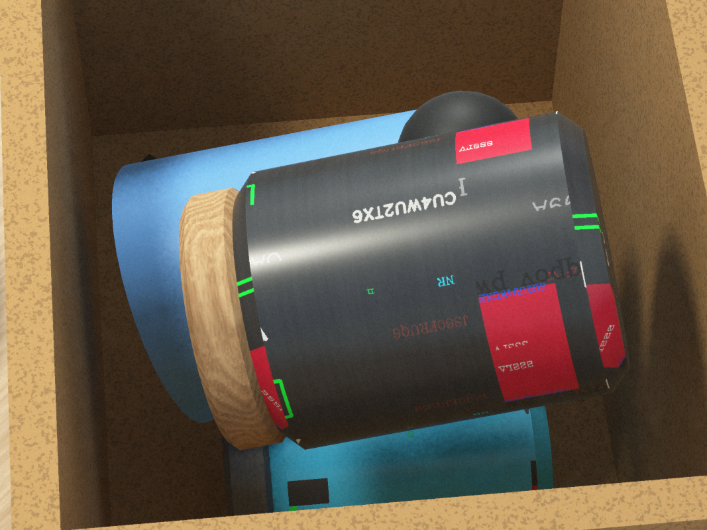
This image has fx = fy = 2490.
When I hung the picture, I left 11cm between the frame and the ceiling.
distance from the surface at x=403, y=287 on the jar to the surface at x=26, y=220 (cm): 10.3
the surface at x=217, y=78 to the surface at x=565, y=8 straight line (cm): 13.1
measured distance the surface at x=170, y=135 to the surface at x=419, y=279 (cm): 31.2
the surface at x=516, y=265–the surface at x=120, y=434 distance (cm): 26.7
